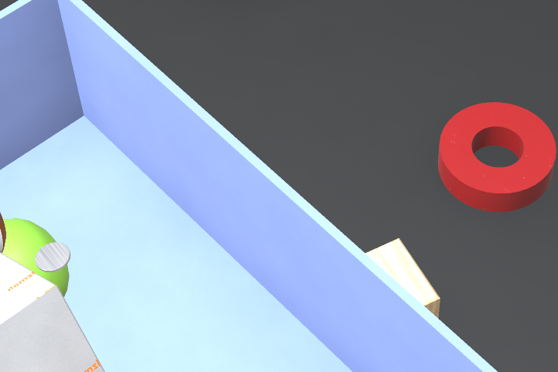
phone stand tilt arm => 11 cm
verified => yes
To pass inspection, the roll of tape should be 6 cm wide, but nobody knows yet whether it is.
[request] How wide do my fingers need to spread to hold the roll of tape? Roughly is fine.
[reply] Approx. 7 cm
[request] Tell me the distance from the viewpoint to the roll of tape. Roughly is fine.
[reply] Approx. 87 cm
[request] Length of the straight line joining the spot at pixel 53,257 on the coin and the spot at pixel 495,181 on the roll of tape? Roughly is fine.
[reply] Approx. 27 cm
